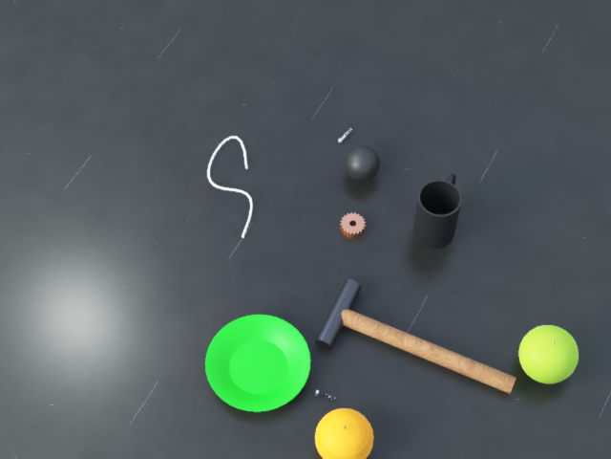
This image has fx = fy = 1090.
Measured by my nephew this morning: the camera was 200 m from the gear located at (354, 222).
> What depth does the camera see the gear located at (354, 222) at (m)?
It looks closer to 1.7 m, so I'd double-check that 200 m.
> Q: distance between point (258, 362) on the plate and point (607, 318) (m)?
0.5 m
